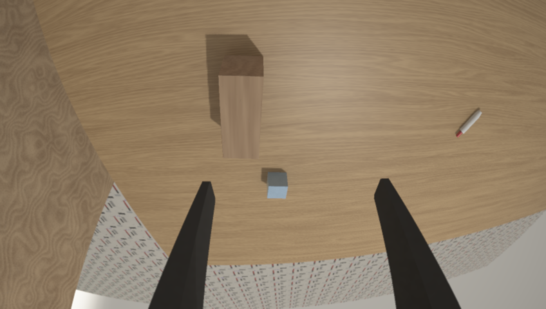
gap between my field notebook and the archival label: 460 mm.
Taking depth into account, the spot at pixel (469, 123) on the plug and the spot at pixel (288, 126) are 258 mm apart.
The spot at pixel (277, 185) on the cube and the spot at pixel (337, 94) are 139 mm apart.
